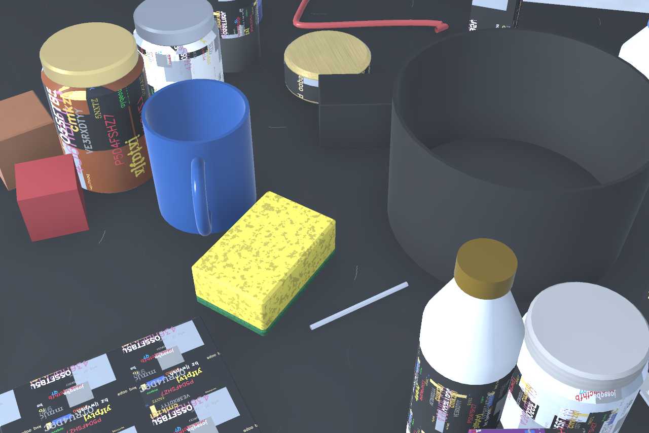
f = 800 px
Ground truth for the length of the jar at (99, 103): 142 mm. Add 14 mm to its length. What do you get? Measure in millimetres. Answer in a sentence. Going by the figure you gave, it's 156 mm.
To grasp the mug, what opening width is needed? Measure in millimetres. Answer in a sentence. Measured across, the mug comes to 81 mm.
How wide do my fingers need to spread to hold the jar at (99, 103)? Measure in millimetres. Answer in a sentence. Measured across, the jar at (99, 103) comes to 79 mm.
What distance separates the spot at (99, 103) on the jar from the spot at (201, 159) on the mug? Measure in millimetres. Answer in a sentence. A string stretched from the spot at (99, 103) on the jar to the spot at (201, 159) on the mug would measure 97 mm.
